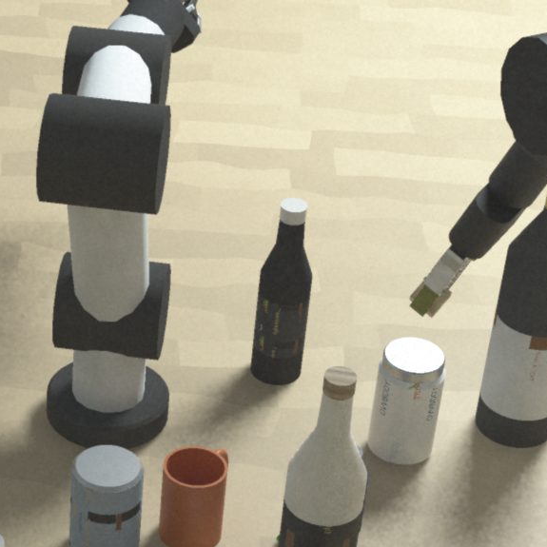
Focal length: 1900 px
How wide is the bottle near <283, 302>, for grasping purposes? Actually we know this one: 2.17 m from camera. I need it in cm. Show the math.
Distance ≈ 217.0 cm (given)
Edge pixels: (259, 288), (309, 294)
Size in the image = √((309 - 259)² + (294 - 288)²) = 50 px
Real size = distance · size in the image / focal length = 217.0 · 50 / 1900 = 5.7 cm
